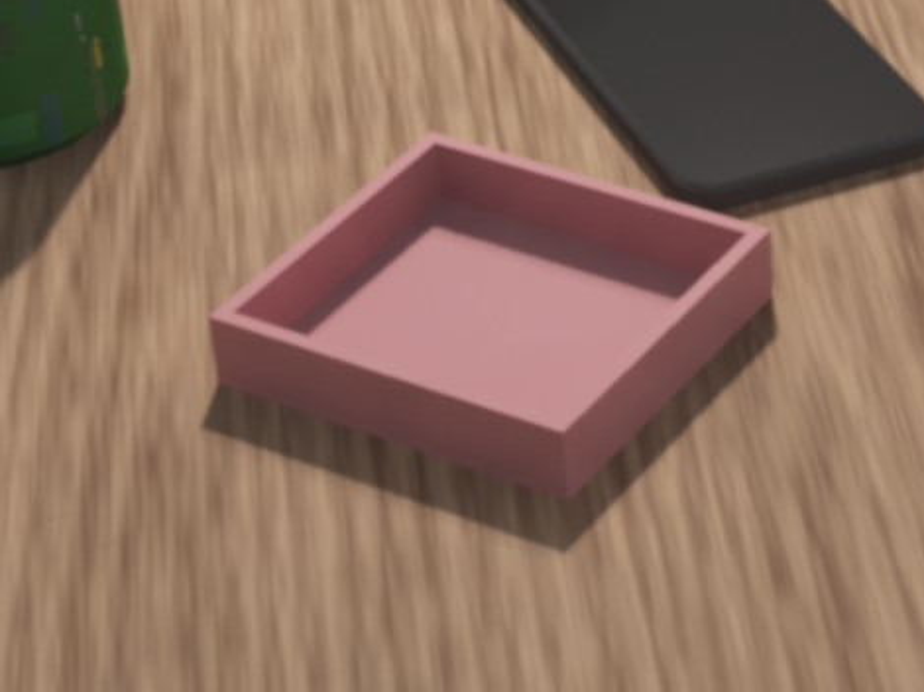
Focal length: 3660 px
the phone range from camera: 1024 mm.
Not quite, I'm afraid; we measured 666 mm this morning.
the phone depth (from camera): 666 mm.
